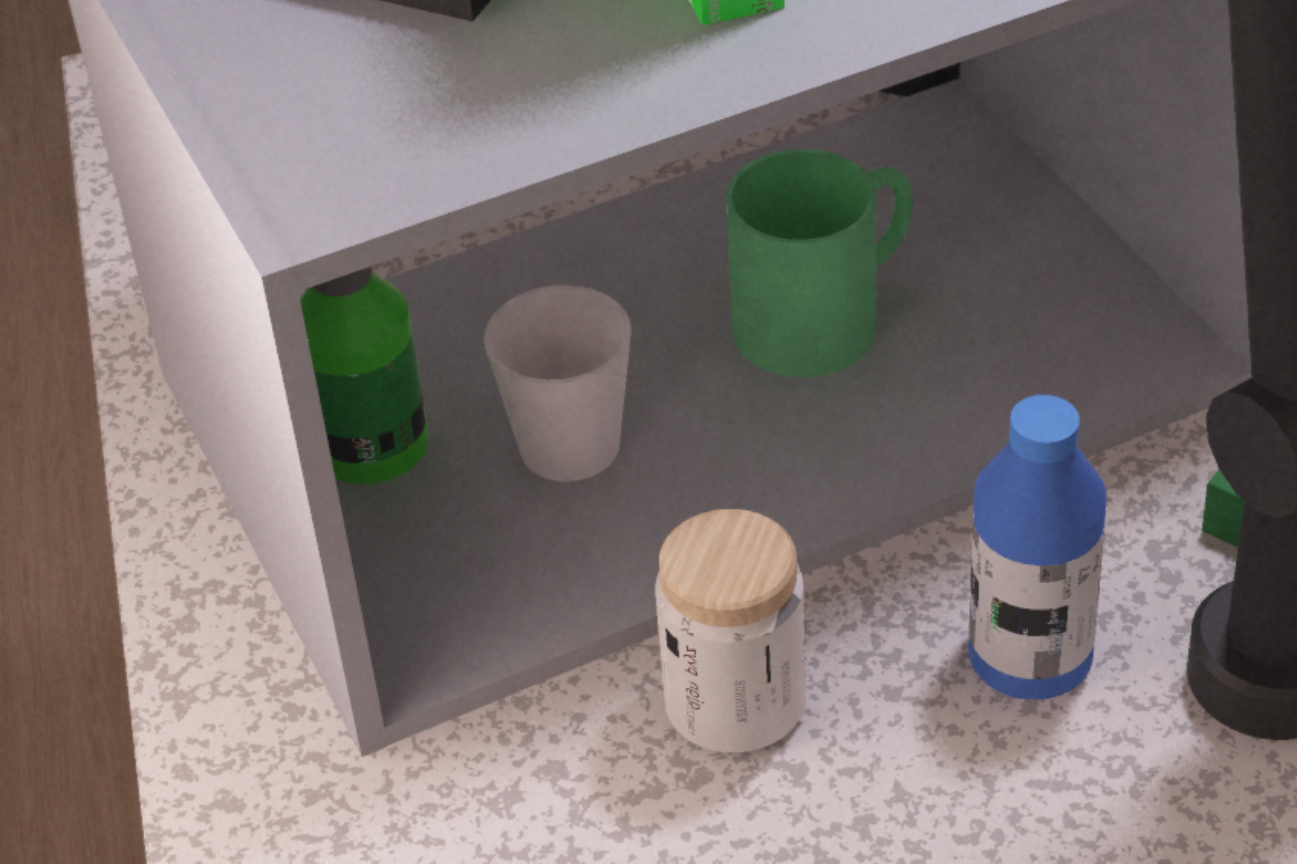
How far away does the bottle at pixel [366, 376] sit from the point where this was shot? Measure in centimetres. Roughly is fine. 127
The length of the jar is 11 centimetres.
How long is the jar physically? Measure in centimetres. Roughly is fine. 11
